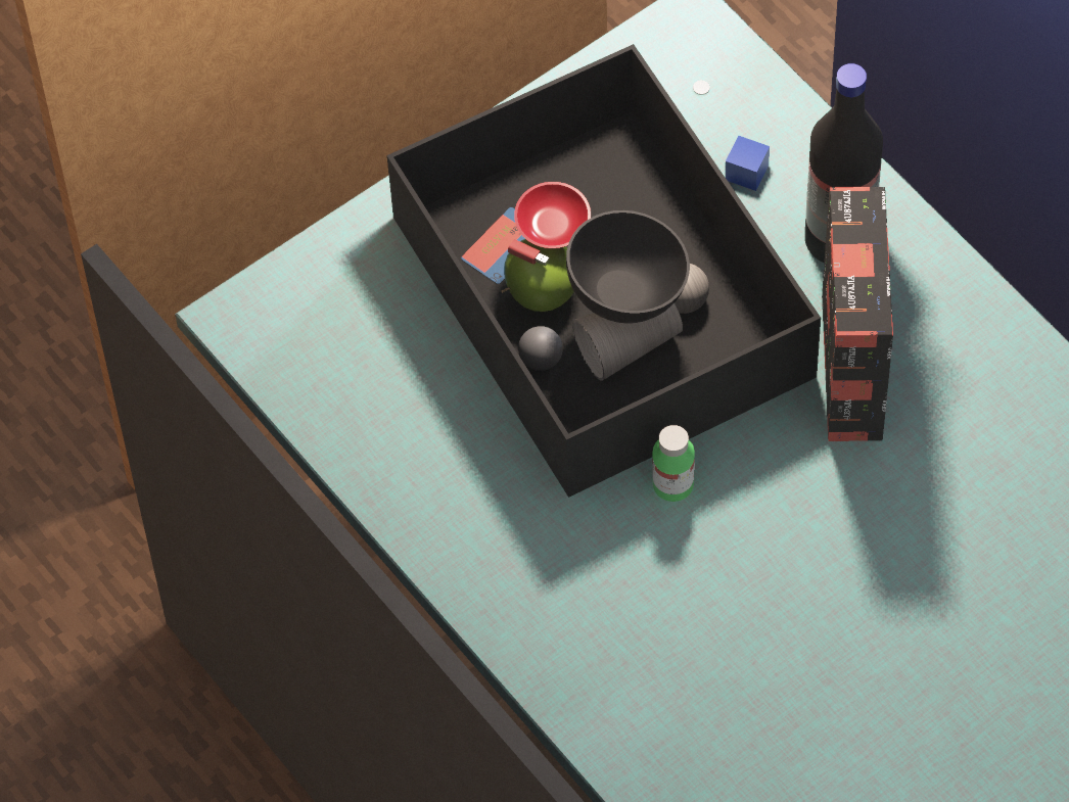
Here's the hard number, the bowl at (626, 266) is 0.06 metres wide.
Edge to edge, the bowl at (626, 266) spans 0.06 metres.
